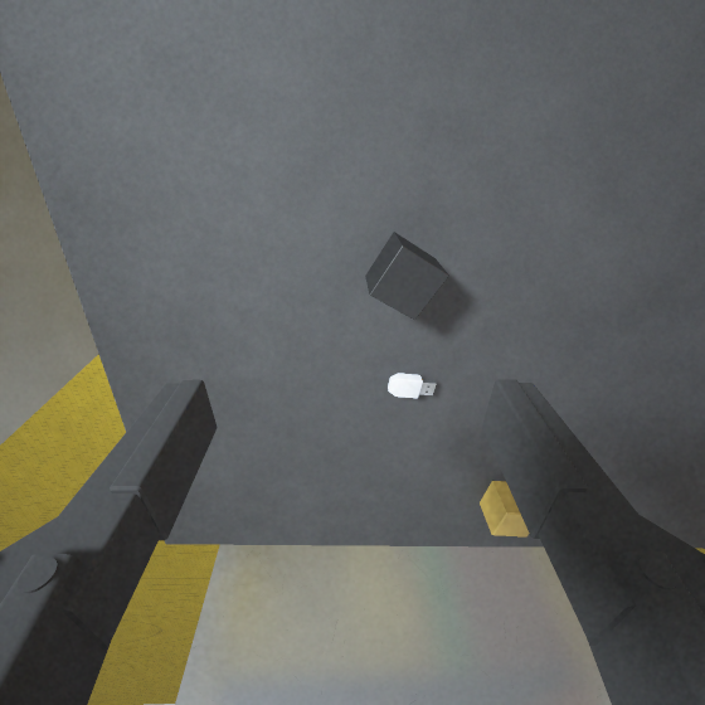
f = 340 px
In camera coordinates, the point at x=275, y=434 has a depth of 11.7 inches.
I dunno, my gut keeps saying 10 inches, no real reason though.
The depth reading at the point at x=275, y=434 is 11.7 inches.
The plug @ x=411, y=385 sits 10.3 inches from the camera.
